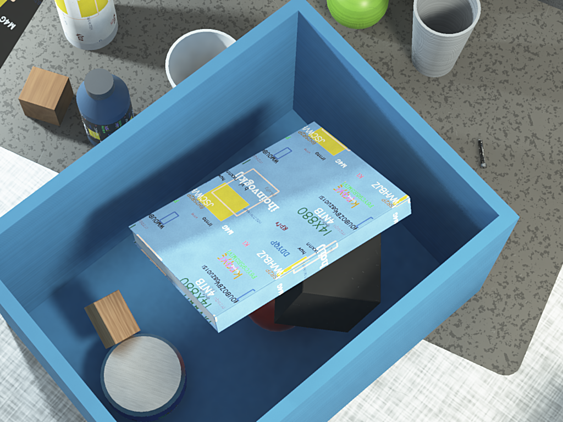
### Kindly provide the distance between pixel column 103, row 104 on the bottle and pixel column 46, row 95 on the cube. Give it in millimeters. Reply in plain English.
Close to 95 mm.

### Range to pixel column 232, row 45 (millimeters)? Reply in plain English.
It's roughly 1181 mm from the lens.

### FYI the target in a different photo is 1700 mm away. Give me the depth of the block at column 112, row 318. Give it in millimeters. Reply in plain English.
Its depth is about 1244 mm.

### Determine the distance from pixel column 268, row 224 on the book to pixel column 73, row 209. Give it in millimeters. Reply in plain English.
190 mm

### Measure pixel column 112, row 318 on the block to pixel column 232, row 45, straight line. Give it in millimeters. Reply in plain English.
Just about 296 mm.

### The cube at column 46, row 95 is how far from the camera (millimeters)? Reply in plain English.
Approximately 1356 mm.

